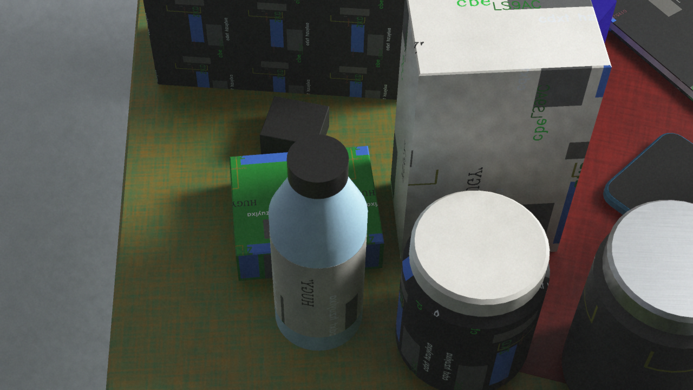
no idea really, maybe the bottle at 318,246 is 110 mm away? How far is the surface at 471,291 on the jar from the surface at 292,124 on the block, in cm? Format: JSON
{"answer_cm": 21.3}
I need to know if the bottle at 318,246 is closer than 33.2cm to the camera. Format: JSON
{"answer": false}
